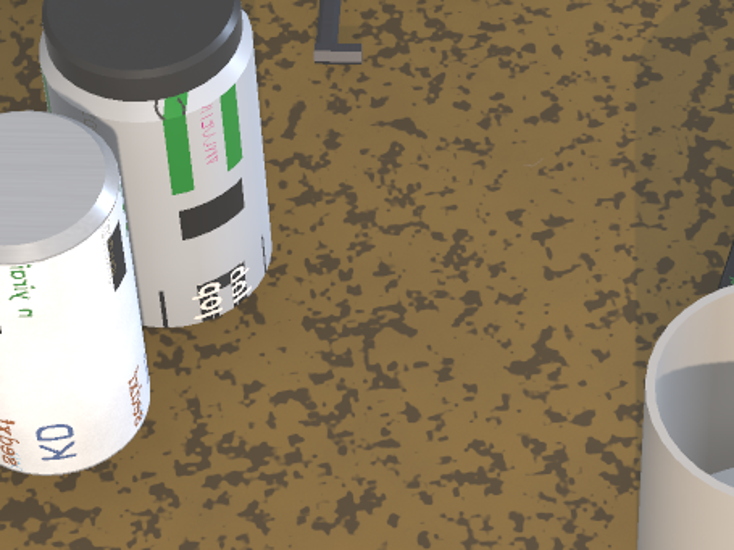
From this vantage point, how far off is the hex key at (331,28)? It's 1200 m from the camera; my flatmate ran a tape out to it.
That 1200 m doesn't fit this picture. I'd estimate 1215 millimetres.
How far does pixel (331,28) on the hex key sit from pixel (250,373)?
166 millimetres
